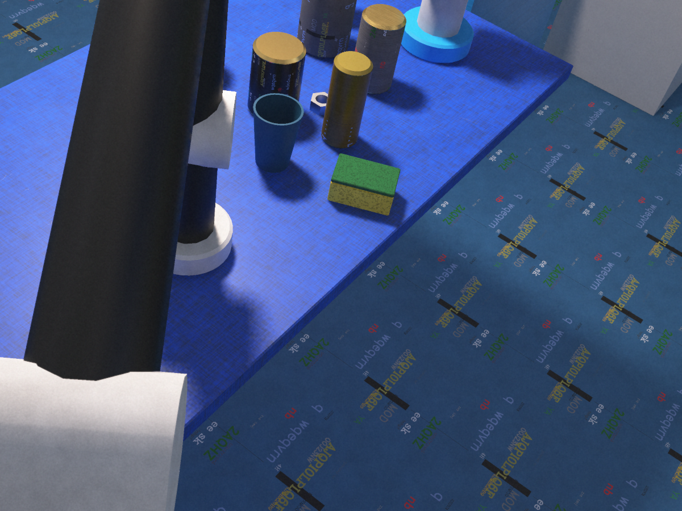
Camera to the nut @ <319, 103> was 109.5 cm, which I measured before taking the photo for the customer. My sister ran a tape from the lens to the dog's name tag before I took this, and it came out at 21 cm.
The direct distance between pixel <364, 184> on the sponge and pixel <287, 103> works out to 13.2 cm.
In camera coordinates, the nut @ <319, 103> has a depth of 109.5 cm.
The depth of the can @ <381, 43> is 108.6 cm.
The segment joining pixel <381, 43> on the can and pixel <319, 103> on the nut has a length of 10.9 cm.
